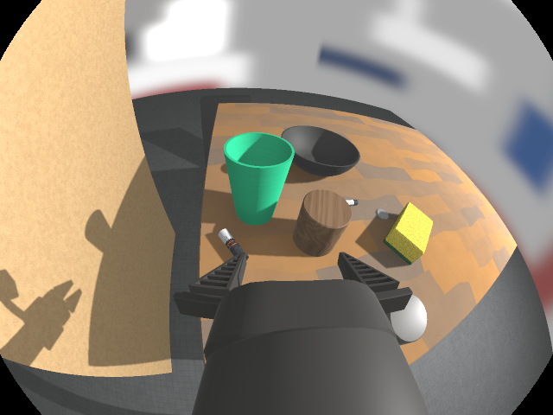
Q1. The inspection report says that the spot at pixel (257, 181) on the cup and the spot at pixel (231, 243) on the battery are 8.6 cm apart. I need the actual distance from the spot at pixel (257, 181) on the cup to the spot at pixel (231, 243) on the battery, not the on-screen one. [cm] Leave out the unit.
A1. 8.6

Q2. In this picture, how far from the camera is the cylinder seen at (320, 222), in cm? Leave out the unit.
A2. 20.6

